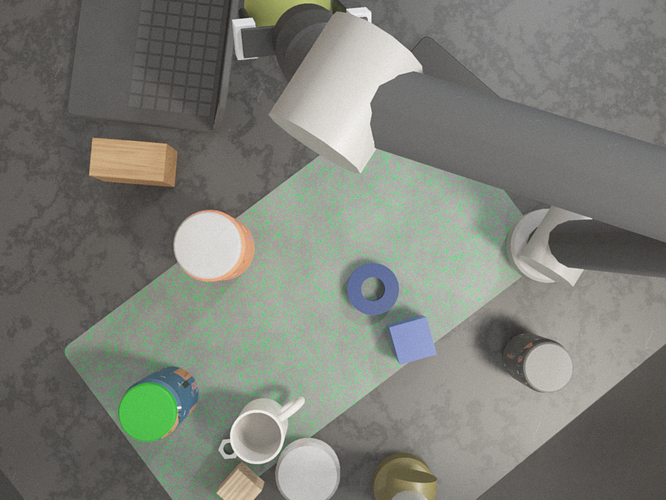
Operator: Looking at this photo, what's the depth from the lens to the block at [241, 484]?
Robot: 39.3 inches
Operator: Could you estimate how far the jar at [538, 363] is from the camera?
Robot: 36.9 inches
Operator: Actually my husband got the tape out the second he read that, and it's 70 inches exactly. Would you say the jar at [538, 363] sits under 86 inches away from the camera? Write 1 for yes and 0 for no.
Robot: 1
